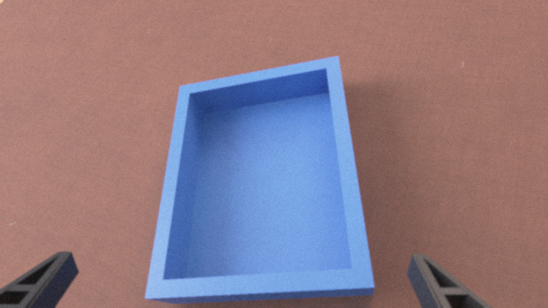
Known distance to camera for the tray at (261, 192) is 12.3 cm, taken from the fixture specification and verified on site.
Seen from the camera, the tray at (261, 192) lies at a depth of 12.3 cm.
